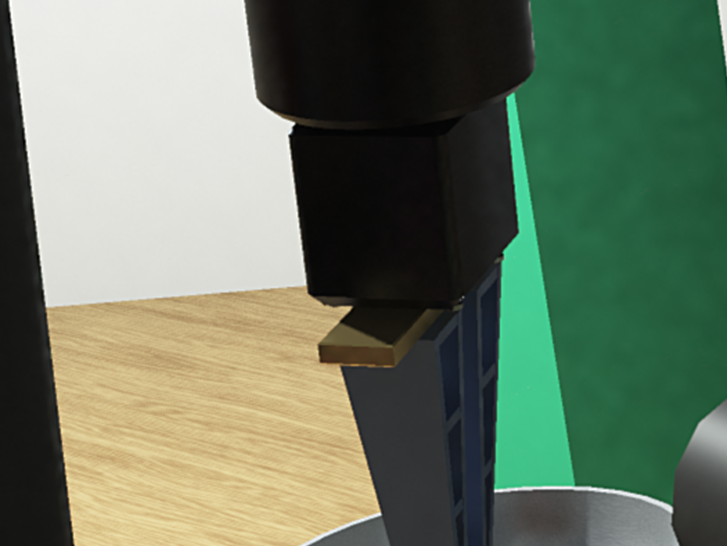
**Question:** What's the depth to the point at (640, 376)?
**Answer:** 274.6 centimetres

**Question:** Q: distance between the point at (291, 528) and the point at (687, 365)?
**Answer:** 71.2 centimetres

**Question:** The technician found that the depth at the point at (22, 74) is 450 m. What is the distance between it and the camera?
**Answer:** I think there's been a mix-up: it looks like 447.7 centimetres, not 450 m.

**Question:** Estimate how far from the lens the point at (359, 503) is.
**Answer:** 338.7 centimetres

